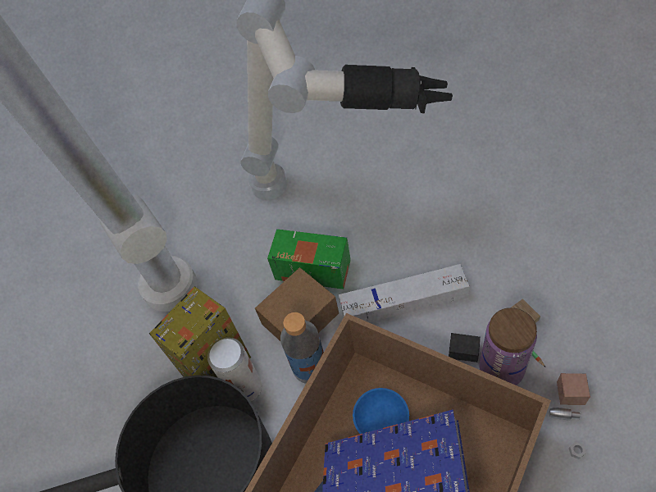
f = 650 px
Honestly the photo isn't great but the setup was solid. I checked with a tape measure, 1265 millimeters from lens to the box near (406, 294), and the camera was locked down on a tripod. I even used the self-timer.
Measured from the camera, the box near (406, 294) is 1265 millimeters away.
